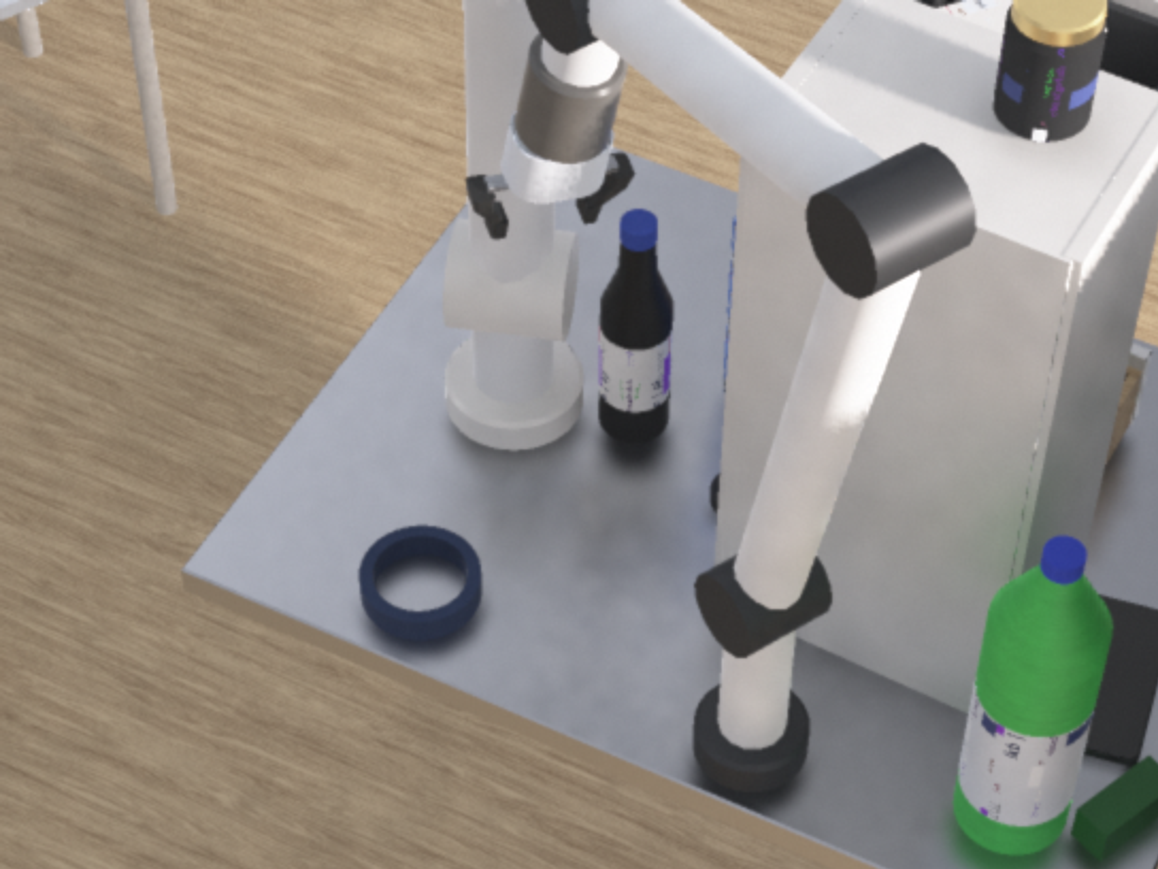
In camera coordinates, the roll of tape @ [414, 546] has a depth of 231 cm.
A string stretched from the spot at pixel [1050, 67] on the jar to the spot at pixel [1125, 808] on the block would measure 60 cm.
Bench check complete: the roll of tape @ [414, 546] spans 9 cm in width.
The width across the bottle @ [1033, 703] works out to 8 cm.
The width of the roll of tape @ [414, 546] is 9 cm.
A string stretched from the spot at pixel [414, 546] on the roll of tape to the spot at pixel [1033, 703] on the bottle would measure 54 cm.
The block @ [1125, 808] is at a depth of 205 cm.
